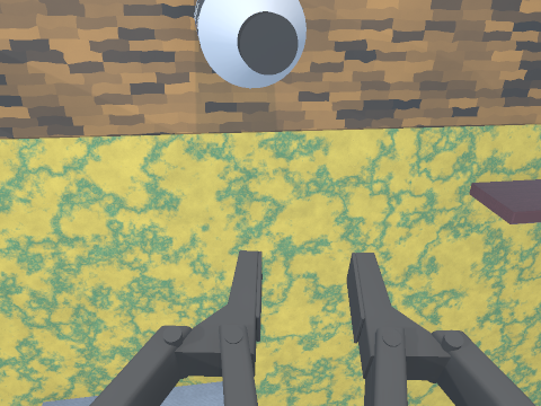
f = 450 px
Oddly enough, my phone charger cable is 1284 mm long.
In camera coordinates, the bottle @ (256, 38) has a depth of 226 mm.
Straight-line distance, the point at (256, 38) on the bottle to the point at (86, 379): 1819 mm.
